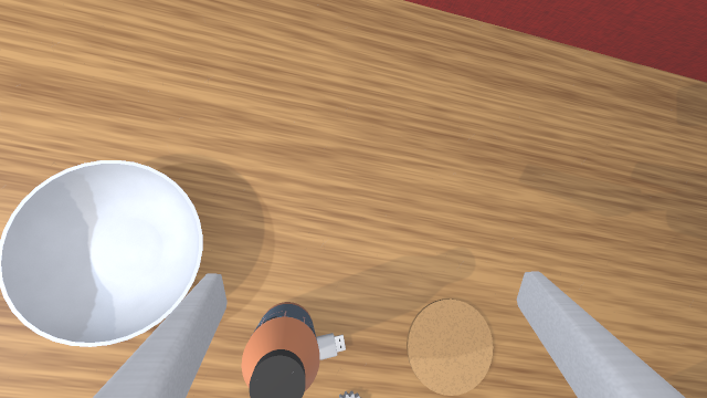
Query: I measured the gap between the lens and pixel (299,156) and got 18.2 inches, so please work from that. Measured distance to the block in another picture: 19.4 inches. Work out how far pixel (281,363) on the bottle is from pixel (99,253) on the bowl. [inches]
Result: I get 11.9 inches.
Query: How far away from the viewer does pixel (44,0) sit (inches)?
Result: The camera is 17.4 inches from pixel (44,0).
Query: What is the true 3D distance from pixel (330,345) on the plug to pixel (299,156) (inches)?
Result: It comes to 9.9 inches.
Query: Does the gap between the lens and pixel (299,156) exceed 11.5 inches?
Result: yep
